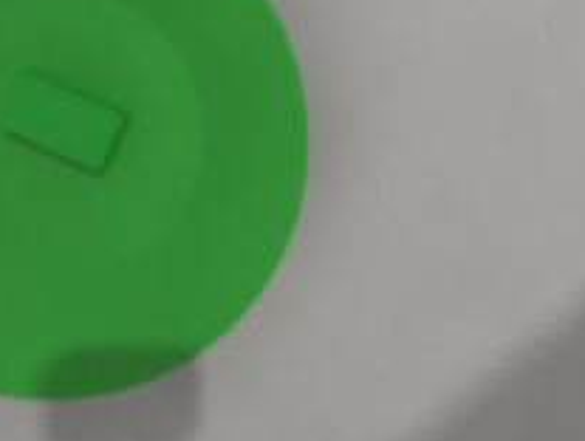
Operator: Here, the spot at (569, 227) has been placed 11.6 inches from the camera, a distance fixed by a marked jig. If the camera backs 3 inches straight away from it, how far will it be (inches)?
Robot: 14.6 inches
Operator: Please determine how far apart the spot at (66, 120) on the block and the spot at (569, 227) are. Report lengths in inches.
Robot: about 6.1 inches
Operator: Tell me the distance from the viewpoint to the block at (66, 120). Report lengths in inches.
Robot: about 11.6 inches
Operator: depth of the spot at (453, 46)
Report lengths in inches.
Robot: about 11.4 inches
